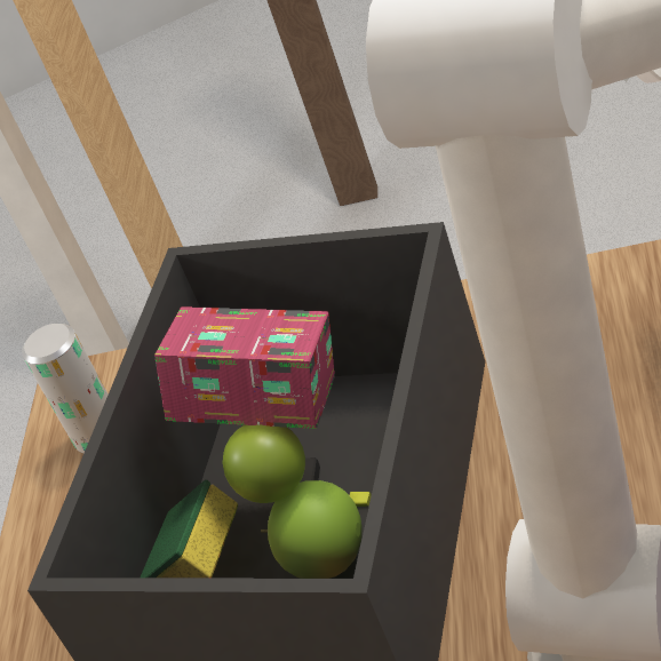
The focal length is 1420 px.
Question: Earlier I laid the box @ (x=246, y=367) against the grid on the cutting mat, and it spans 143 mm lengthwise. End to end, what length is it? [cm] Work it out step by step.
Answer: Physical size: about 14.3 cm (as stated)
There's nothing to calculate: the length is 14.3 cm.
